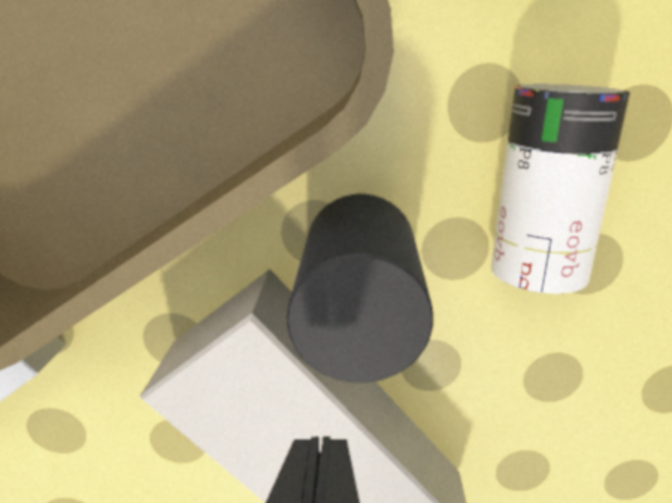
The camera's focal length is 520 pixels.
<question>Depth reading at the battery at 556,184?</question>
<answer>~5.9 inches</answer>
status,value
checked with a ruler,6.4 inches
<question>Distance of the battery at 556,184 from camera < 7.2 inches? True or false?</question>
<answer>True</answer>
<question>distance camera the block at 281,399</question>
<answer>~7.5 inches</answer>
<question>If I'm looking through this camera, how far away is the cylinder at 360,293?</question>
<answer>~5.8 inches</answer>
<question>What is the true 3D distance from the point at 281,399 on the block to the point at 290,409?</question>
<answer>~0.2 inches</answer>
